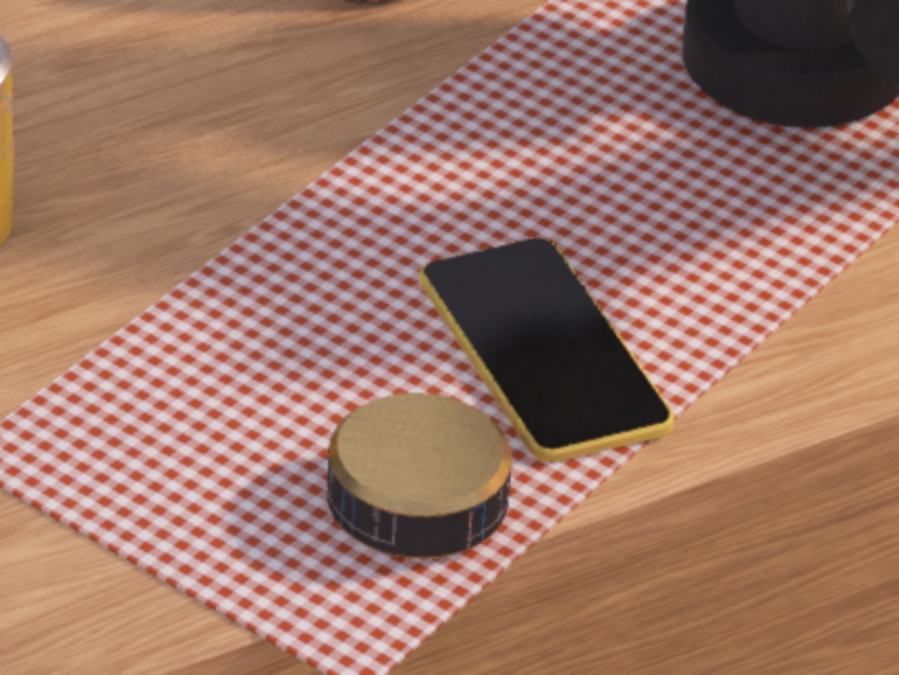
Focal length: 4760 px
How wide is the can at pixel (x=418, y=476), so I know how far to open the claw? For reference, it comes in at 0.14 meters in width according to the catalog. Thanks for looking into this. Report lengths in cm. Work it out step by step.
Actual size ≈ 14.0 cm (your figure)
Answer: 14.0 cm
